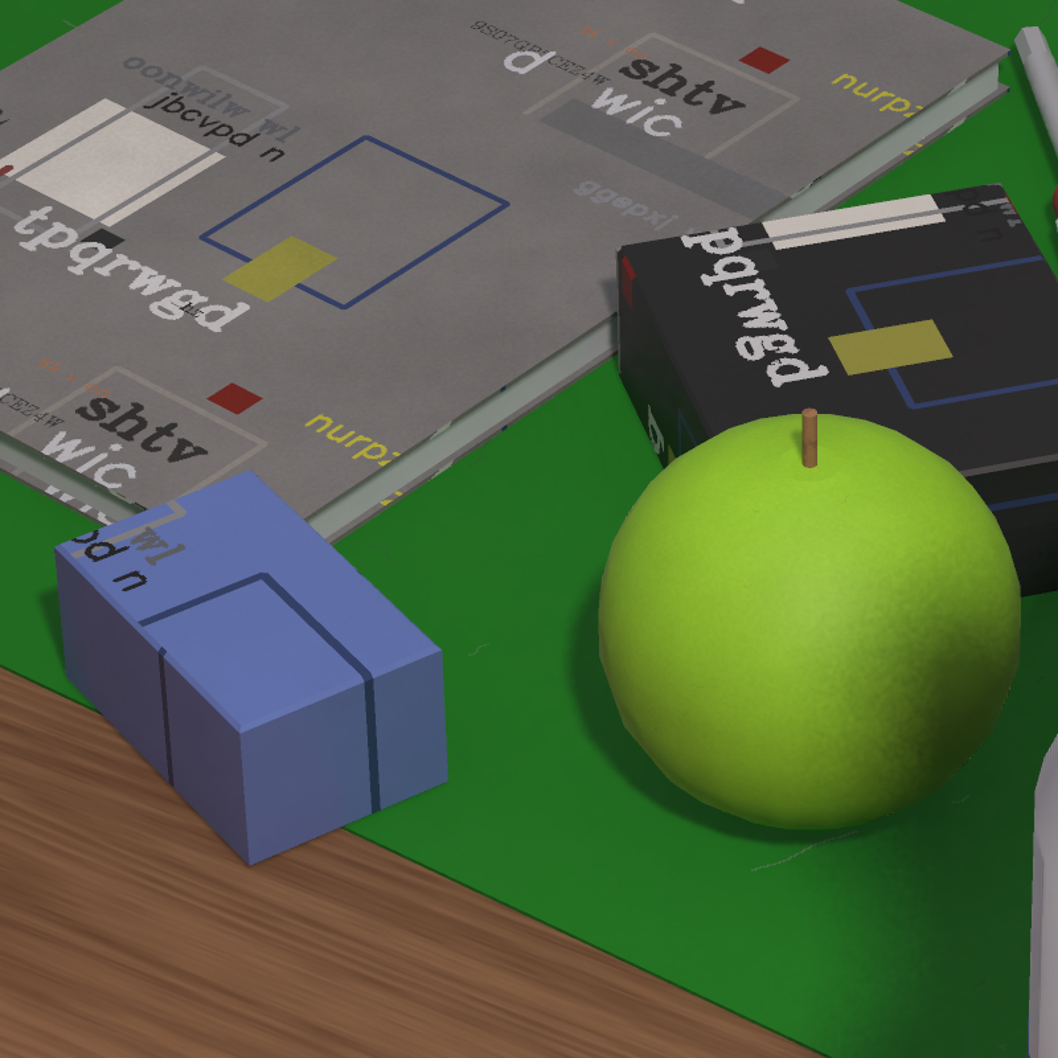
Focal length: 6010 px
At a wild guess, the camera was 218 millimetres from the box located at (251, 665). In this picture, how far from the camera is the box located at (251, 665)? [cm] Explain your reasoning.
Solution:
Real size: about 4.8 cm
Edge pixels: (149, 762), (351, 566)
Size in the image = sqrt((351 - 149)^2 + (762 - 566)^2) = 281 px
Distance = focal length * real size / size in the image = 6010 * 4.8 / 281 = 102.7 cm
